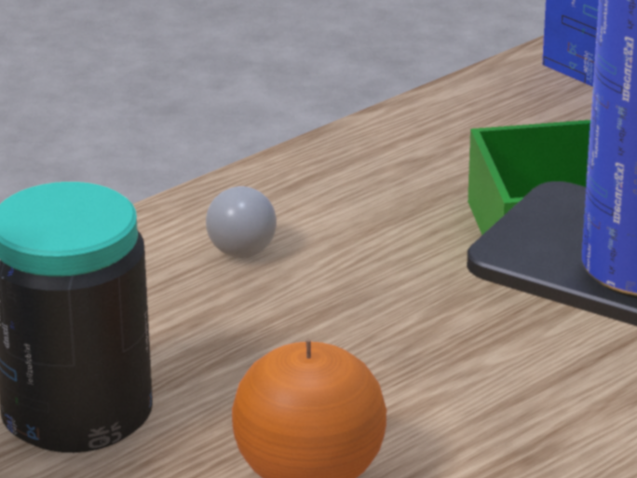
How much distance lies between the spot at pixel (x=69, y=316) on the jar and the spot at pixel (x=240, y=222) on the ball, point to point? Close to 0.217 m.
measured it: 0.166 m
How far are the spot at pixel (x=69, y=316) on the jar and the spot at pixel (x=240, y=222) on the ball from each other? It comes to 0.166 m.
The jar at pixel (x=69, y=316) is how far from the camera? 0.843 m.
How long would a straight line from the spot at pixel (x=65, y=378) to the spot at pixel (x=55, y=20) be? Straight line: 1.759 m.
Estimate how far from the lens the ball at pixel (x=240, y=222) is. It's 0.993 m away.
